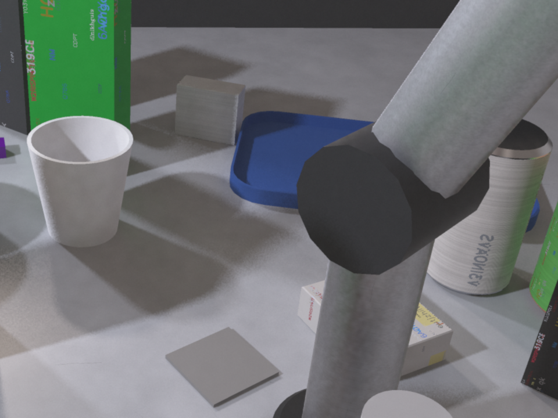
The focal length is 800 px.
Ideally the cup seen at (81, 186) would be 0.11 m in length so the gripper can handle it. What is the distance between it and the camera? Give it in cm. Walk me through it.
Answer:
Actual span ≈ 10.3 cm
Opposite edges: (61, 243), (84, 116)
Apparent span = √((84 - 61)² + (243 - 116)²) = 129 px
Depth = focal length × actual span / apparent span = 800 × 10.3 / 129 = 63.9 cm
